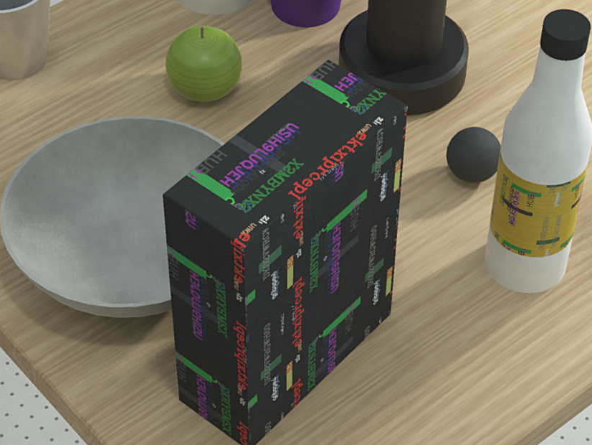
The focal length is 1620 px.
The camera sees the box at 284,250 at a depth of 96.8 centimeters.
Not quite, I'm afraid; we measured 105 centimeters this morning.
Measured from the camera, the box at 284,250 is 105 centimeters away.
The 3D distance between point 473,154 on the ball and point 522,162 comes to 14.6 centimeters.
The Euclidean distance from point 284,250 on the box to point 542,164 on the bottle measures 22.5 centimeters.
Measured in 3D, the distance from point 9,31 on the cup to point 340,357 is 41.3 centimeters.
